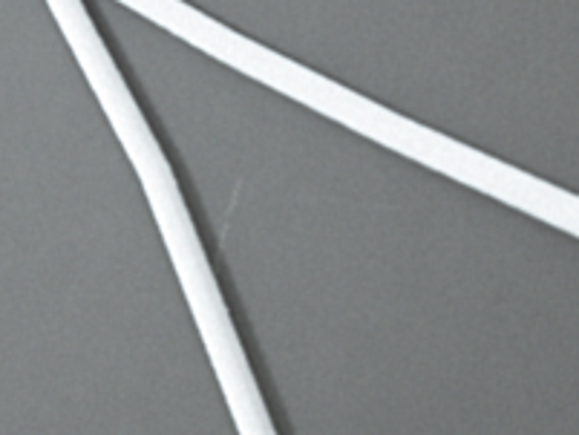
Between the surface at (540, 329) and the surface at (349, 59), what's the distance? 0.039m.
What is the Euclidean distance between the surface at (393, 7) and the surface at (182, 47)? 0.029m.
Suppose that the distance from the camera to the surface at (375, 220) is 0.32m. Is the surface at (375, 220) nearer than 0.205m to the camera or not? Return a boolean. False
